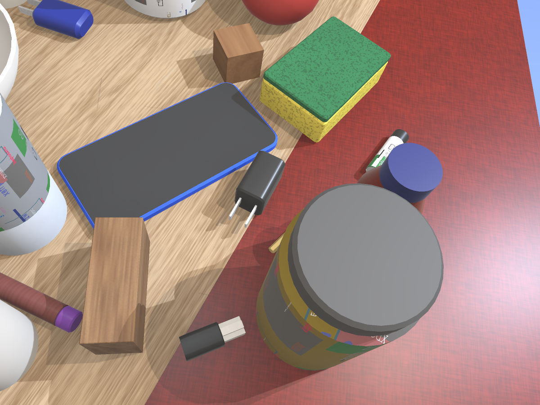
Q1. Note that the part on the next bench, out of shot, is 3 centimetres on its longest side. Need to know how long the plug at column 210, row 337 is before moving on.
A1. 4.1 centimetres

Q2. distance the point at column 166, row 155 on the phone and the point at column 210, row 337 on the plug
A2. 14.2 centimetres

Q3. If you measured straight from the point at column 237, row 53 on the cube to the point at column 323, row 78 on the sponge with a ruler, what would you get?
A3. 7.4 centimetres

